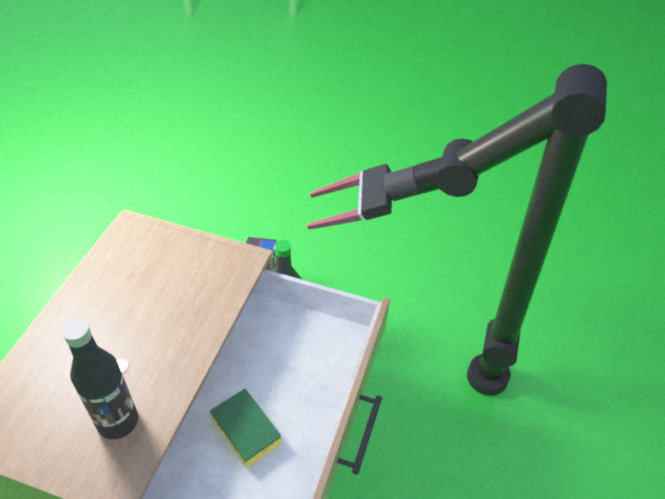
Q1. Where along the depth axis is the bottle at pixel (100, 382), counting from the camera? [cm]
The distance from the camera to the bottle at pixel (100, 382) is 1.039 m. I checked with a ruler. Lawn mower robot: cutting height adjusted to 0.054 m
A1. From what you told me, 103.9 centimetres.

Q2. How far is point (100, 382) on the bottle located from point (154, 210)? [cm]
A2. Straight line: 118.5 centimetres.

